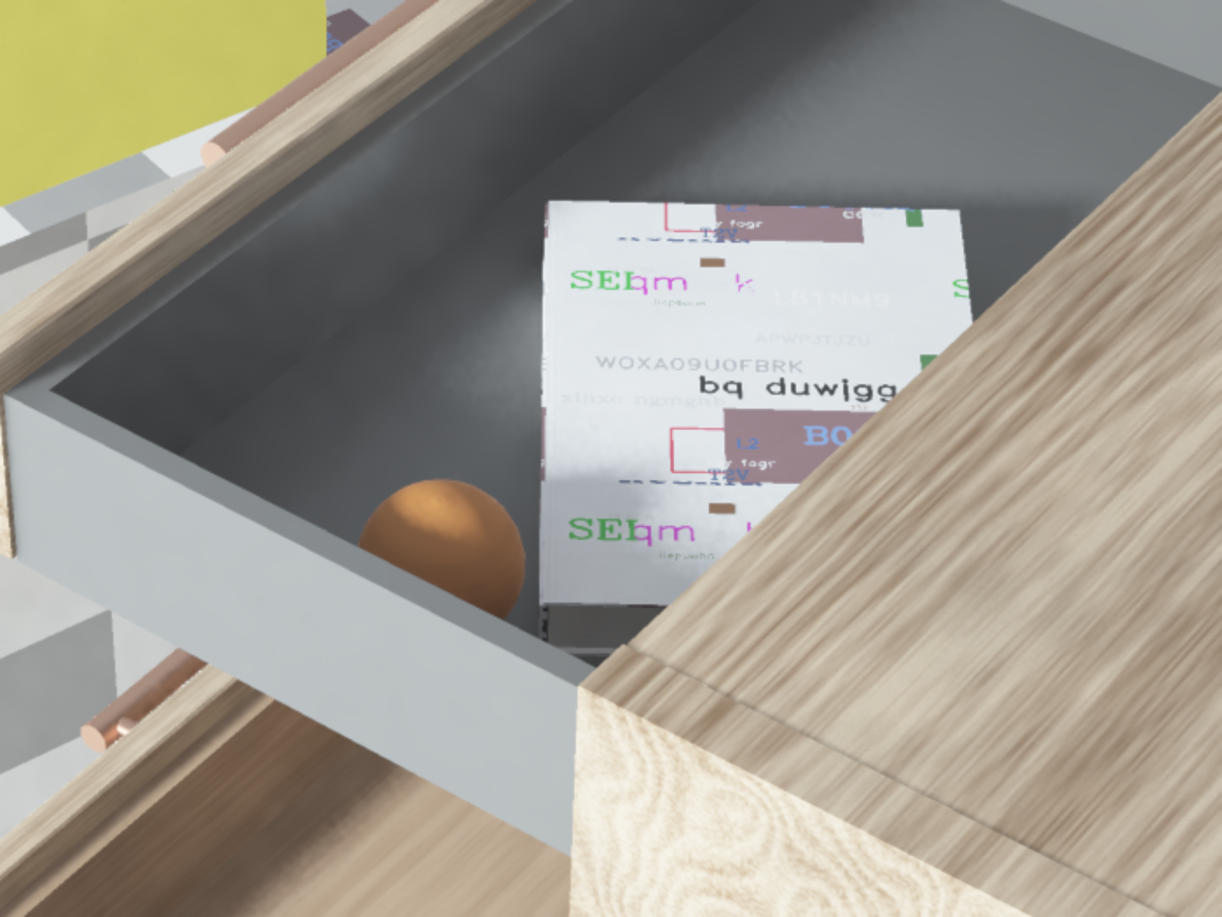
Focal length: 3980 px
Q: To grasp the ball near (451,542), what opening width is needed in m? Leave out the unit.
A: 0.038
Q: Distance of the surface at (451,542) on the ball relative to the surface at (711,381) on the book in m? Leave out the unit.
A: 0.117
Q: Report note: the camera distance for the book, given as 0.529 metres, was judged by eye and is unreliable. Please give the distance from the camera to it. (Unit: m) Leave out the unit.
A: 1.069
